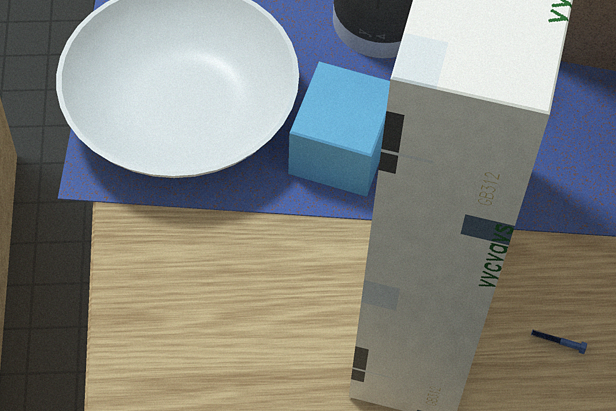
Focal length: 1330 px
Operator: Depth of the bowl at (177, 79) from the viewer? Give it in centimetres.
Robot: 80cm
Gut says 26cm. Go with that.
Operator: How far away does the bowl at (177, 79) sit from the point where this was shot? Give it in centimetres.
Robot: 80cm
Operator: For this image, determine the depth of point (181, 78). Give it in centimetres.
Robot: 80cm
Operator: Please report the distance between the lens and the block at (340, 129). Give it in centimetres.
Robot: 73.5cm
